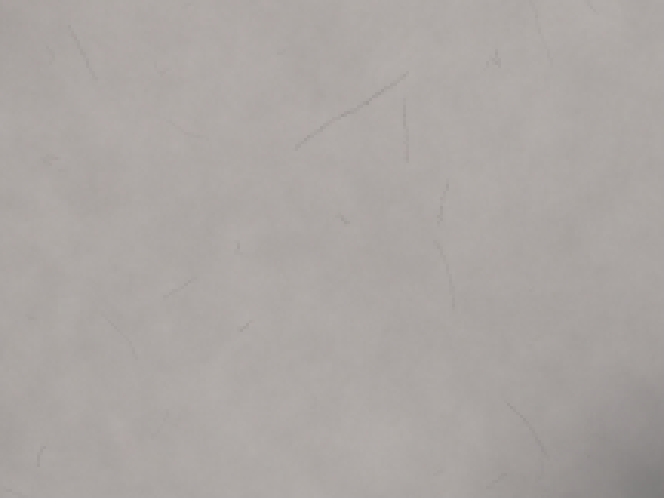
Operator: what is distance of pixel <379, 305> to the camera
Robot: 180 mm
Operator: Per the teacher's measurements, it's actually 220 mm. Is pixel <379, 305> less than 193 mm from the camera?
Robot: No
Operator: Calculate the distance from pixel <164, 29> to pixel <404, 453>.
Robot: 114 mm
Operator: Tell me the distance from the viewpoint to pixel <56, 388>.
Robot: 244 mm
